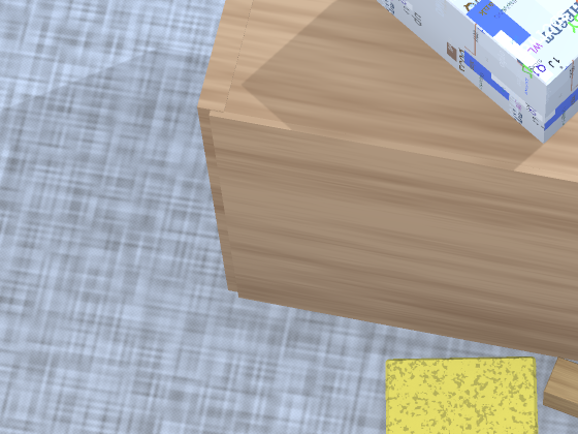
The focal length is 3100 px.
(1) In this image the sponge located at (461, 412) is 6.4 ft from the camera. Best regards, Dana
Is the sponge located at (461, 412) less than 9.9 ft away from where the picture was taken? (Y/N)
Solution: Y
